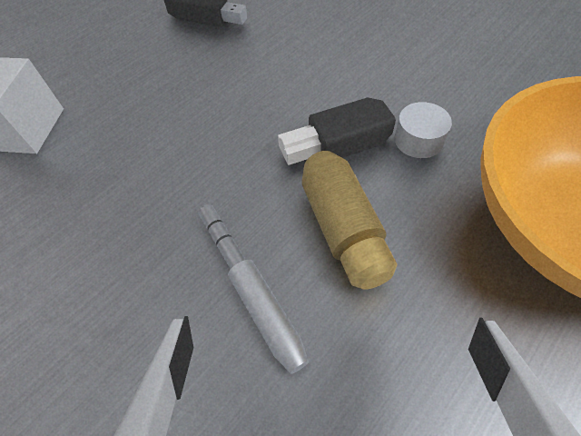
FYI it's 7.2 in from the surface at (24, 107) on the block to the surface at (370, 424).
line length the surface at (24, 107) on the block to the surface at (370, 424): 7.2 in
